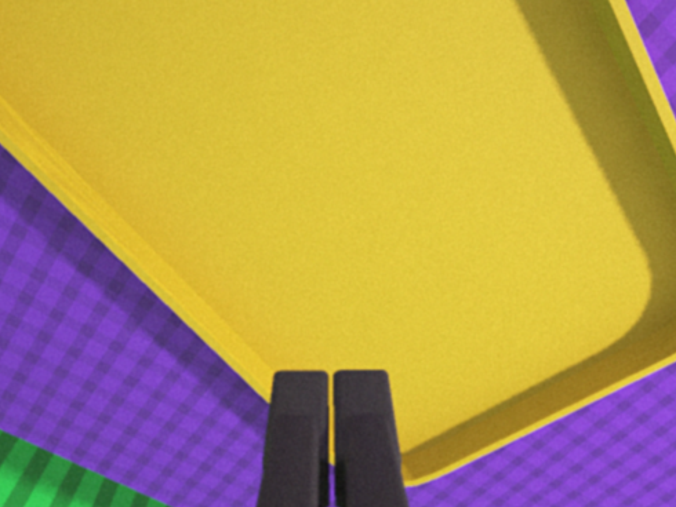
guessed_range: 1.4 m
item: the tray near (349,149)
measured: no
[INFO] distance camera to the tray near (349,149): 0.217 m.
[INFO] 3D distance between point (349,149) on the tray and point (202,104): 0.056 m.
